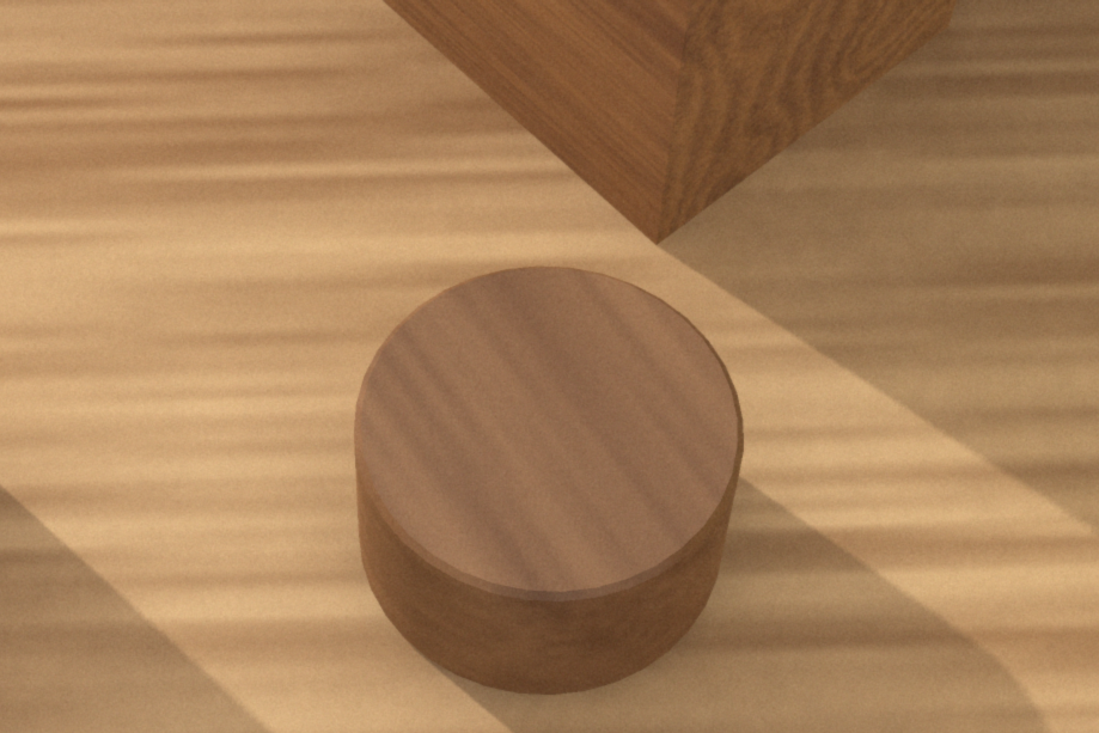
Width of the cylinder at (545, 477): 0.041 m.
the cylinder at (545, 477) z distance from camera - 0.276 m.
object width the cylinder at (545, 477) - 0.041 m.
